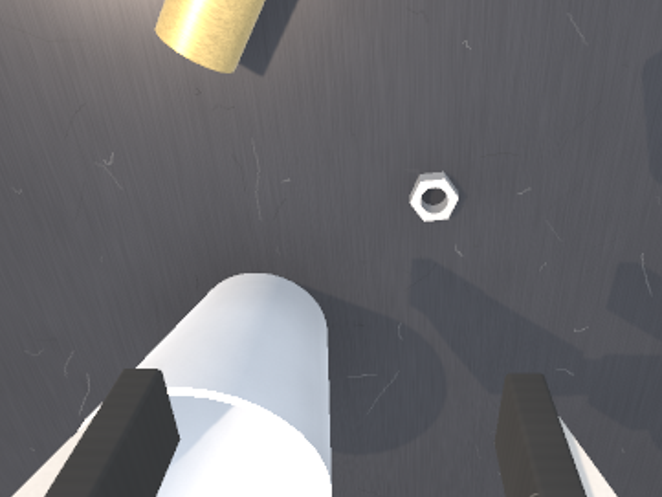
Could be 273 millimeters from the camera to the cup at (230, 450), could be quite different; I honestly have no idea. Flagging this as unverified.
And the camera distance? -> 232 millimeters.
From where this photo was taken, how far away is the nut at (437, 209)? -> 217 millimeters.
